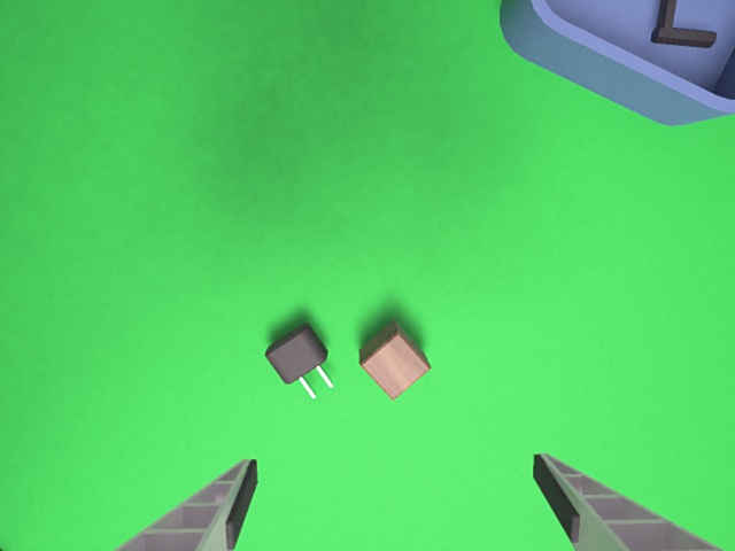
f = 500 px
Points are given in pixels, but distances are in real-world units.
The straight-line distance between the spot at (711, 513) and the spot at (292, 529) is 28.6 cm.
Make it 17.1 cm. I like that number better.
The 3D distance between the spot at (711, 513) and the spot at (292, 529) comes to 28.6 cm.
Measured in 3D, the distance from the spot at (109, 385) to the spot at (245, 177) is 15.8 cm.
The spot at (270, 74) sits 28.8 cm from the camera.
